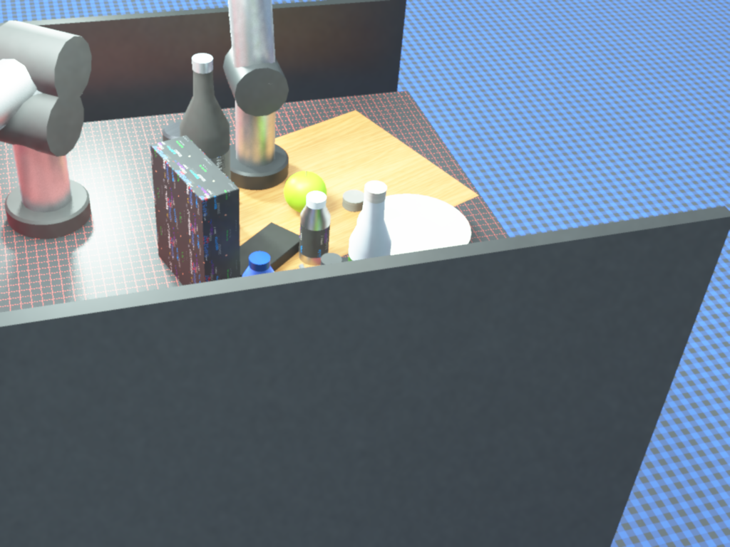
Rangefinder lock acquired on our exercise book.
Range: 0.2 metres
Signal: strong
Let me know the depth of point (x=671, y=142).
3.17 metres.

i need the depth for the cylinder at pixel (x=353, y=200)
1.71 metres.

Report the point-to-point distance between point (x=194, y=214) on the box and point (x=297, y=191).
0.3 metres.

